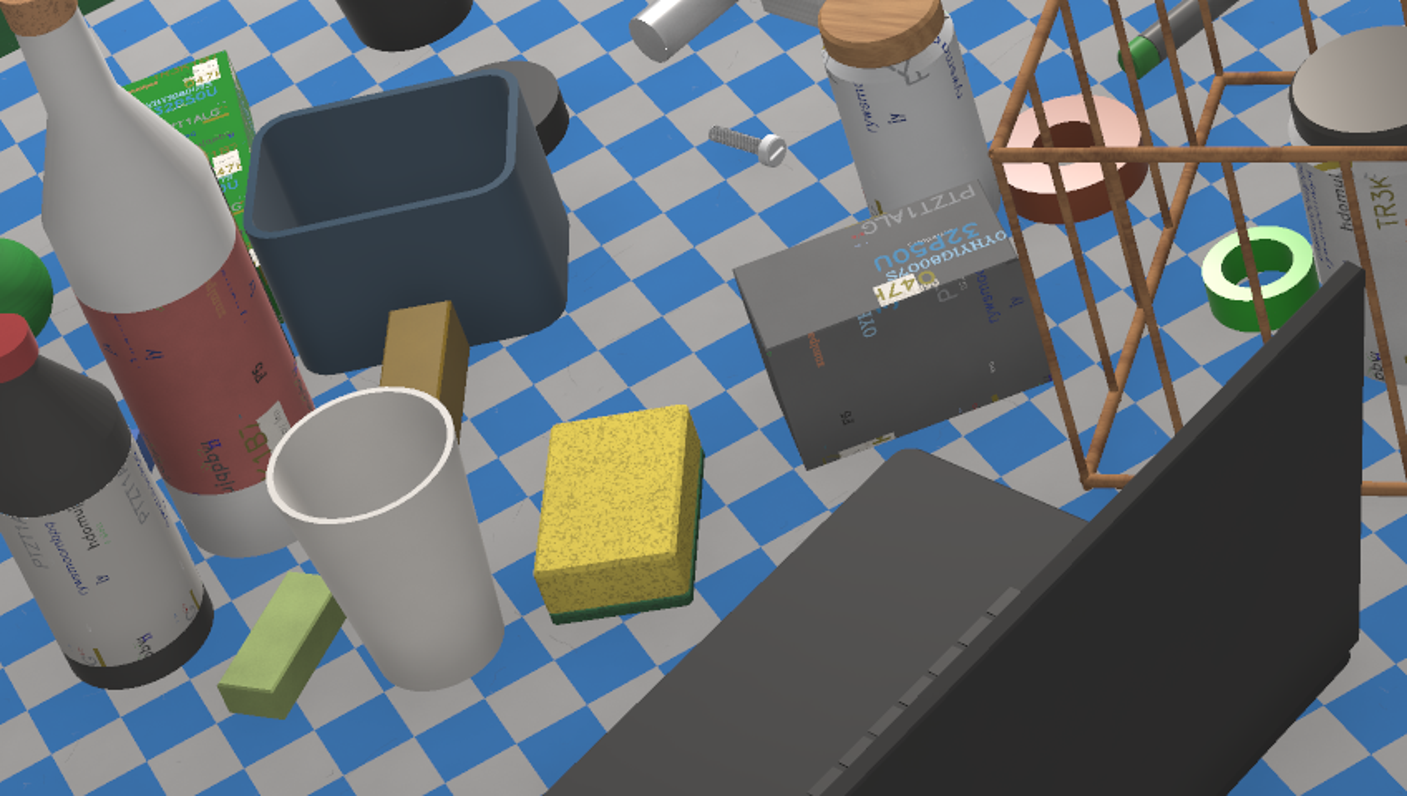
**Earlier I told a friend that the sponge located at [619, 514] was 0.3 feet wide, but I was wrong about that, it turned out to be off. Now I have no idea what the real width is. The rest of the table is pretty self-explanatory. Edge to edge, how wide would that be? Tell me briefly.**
Something like 0.2 feet.

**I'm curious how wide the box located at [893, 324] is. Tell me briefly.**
It's about 0.4 feet across.

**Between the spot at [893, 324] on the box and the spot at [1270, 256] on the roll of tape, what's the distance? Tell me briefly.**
It comes to 0.6 feet.

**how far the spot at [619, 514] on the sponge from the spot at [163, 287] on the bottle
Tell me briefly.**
Estimated: 0.7 feet.

